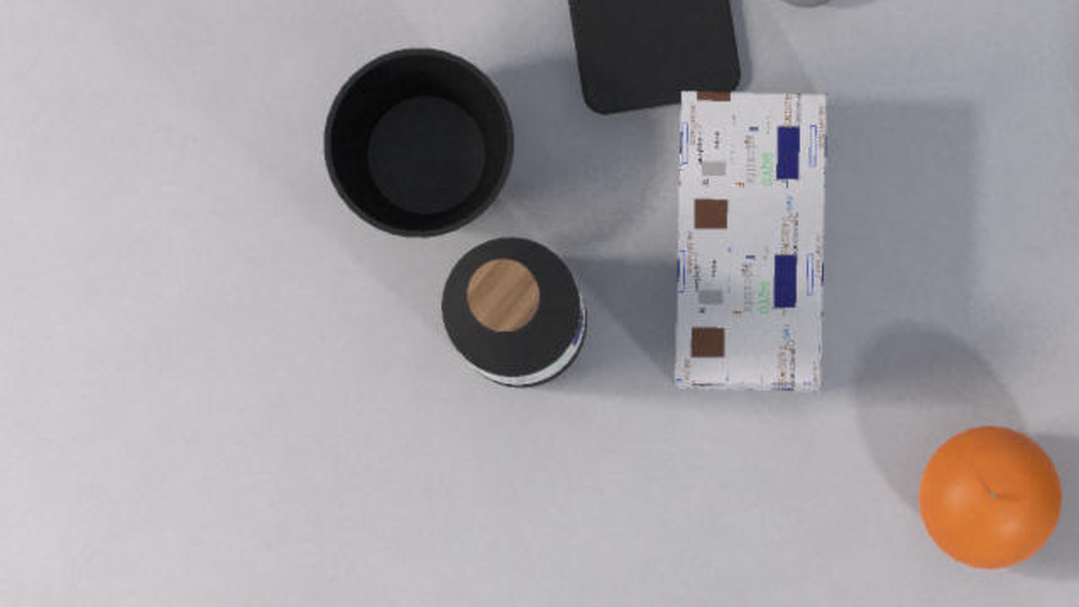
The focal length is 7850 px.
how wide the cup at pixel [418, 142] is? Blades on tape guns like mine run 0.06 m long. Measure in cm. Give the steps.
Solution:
Distance from the camera ≈ 348.8 cm
Edge pixels: (323, 142), (513, 142)
Size in the image = 513 - 323 = 190 px
Physical size = distance from the camera × size in the image / focal length = 348.8 × 190 / 7850 = 8.4 cm
